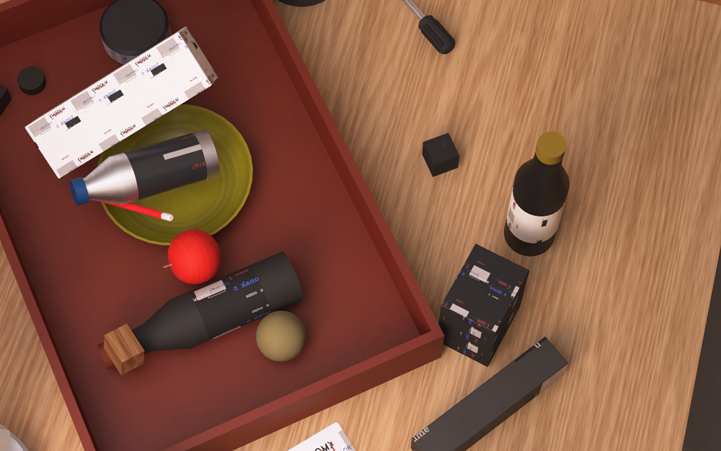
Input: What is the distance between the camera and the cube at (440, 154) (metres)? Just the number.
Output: 1.78
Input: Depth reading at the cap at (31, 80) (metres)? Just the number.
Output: 1.84
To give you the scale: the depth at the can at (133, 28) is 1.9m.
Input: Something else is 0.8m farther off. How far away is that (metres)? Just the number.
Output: 2.7
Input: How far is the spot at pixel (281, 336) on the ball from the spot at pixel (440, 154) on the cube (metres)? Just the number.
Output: 0.31
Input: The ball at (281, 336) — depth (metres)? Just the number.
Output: 1.72
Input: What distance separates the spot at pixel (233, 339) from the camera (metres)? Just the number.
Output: 1.77
